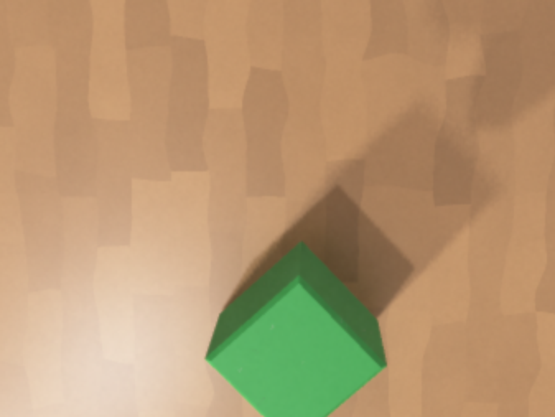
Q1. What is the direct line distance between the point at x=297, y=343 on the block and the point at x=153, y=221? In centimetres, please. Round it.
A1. 6 cm.

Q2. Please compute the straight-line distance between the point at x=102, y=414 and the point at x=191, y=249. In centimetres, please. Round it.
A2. 6 cm.

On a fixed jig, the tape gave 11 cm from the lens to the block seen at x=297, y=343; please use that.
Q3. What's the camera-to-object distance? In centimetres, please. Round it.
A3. 11 cm.

